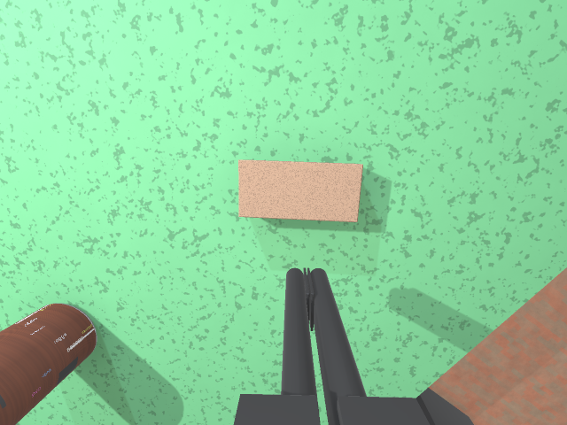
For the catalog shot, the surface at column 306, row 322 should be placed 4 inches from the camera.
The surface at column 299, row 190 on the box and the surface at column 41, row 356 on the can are 10.8 inches apart.
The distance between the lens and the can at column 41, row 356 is 8.7 inches.
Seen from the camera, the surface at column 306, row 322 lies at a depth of 4.1 inches.
